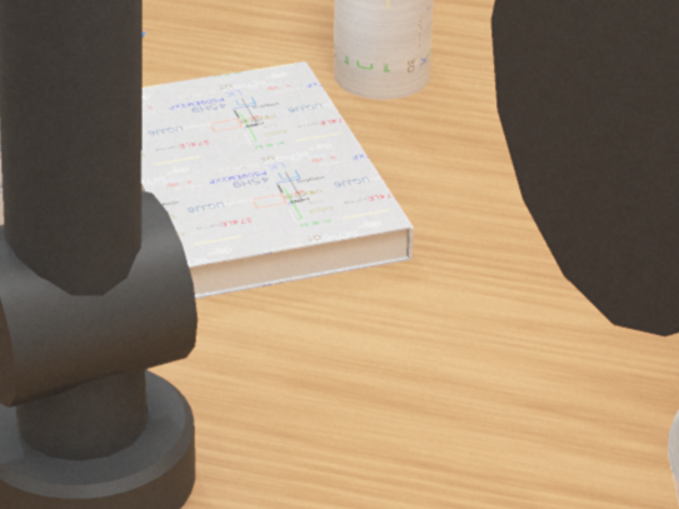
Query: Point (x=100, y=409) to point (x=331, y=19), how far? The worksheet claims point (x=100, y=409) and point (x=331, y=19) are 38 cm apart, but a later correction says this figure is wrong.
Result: about 46.4 cm
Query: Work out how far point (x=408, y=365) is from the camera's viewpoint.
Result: about 113.9 cm
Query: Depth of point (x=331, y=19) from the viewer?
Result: about 141.7 cm
